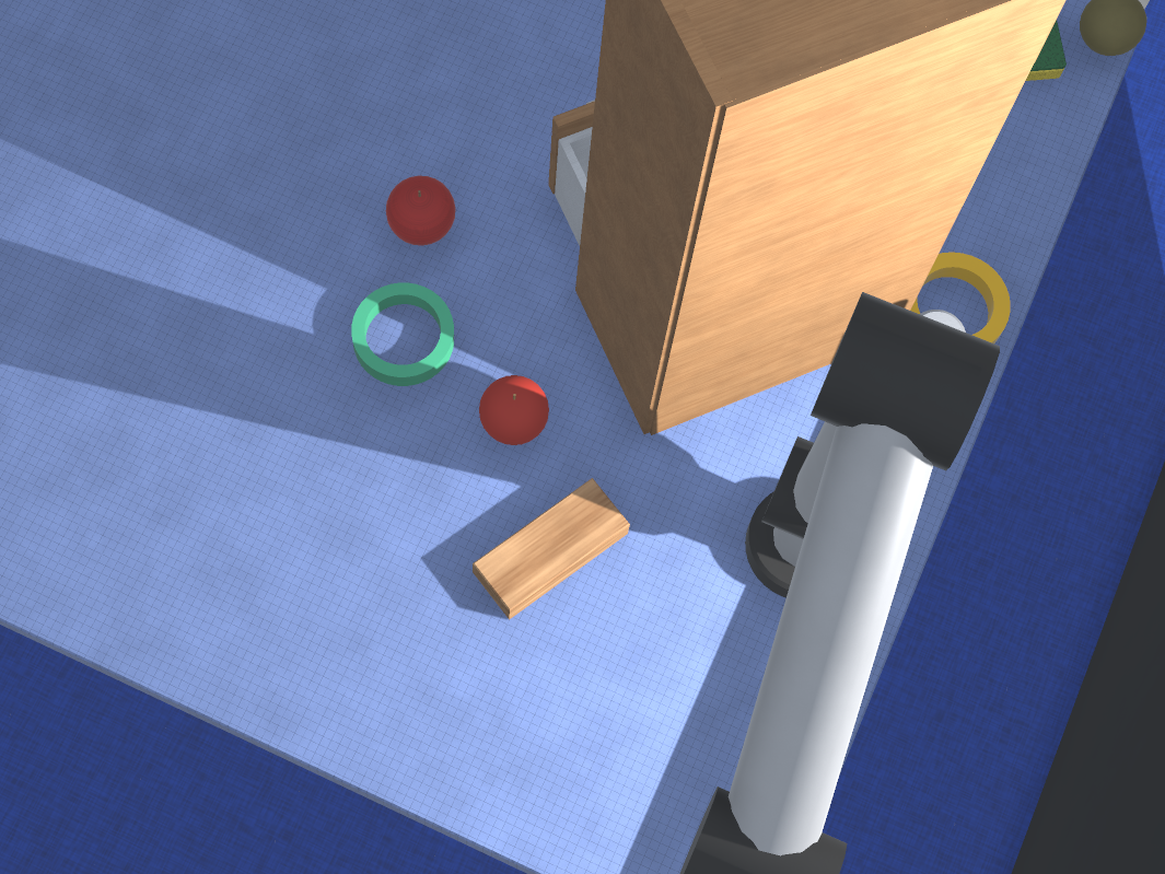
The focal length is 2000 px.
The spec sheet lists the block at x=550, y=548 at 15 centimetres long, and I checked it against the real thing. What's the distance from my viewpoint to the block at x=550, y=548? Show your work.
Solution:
Real size = 15.0 cm (given)
Edge pixels: (489, 592), (613, 503)
Size in pixels = sqrt((613 - 489)**2 + (592 - 503)**2) = 153 px
Distance = focal length * real size / size in pixels = 2000 * 15.0 / 153 = 196.1 cm
